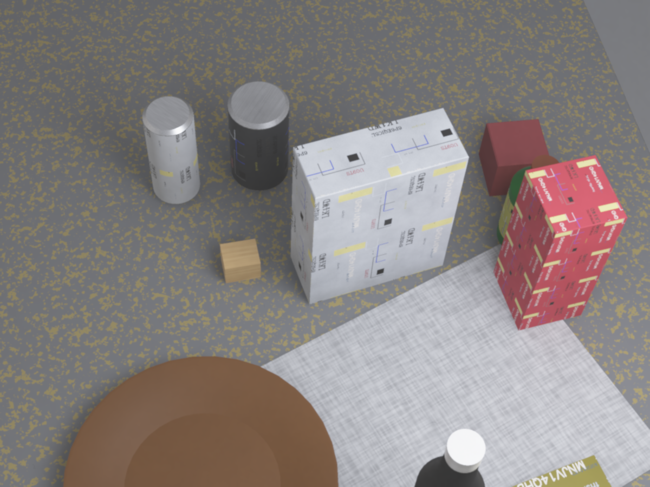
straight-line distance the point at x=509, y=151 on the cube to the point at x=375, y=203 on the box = 24 cm.
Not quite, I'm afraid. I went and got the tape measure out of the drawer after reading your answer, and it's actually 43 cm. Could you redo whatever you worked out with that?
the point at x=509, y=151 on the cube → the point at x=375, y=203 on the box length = 43 cm.
